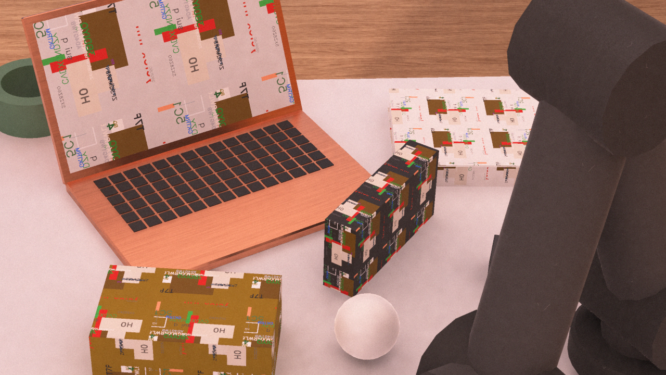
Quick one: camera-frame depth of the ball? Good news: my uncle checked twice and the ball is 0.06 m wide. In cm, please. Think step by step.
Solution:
Actual span = 6.0 cm (from the question)
Opposite edges: (334, 326), (399, 326)
Span in pixels = 399 − 334 = 65 px
Focal length ≈ 1430 px
Distance = focal length × actual span ÷ span in pixels = 1430 × 6.0 ÷ 65 = 132.0 cm
